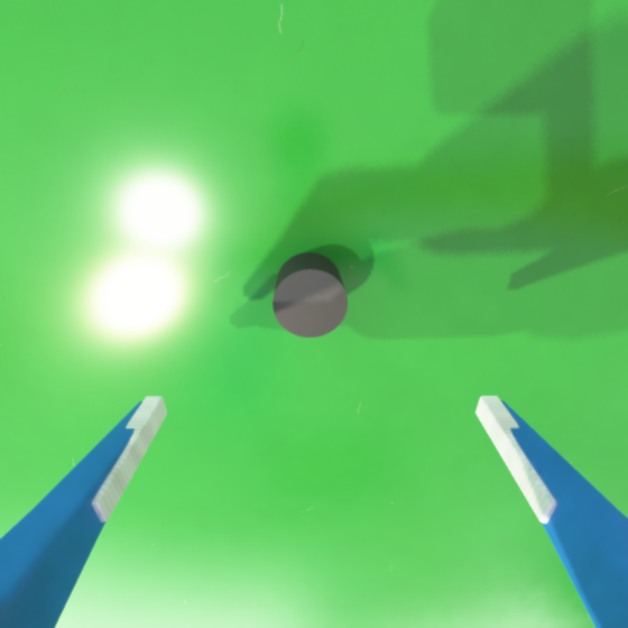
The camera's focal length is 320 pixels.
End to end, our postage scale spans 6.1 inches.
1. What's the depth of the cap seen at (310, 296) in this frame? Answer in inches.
4.6 inches.
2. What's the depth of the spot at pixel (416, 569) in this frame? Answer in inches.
9.5 inches.
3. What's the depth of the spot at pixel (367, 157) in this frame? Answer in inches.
4.6 inches.
